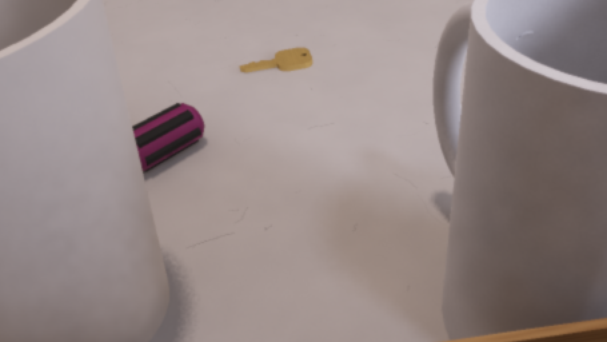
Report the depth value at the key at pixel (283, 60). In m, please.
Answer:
0.322 m
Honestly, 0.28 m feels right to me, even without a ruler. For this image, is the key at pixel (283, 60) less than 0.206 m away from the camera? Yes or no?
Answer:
no
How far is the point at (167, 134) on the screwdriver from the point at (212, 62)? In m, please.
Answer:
0.099 m
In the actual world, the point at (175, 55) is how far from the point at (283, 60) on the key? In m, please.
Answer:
0.076 m
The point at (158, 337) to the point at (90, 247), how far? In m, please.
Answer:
0.056 m
